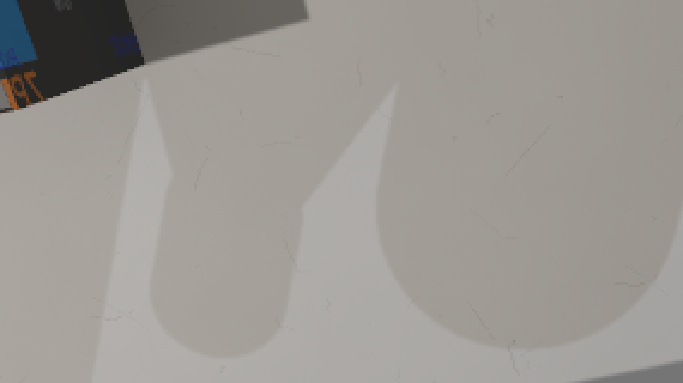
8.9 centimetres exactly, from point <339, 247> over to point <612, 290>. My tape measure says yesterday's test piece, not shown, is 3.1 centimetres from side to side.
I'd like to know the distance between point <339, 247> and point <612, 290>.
8.9 centimetres
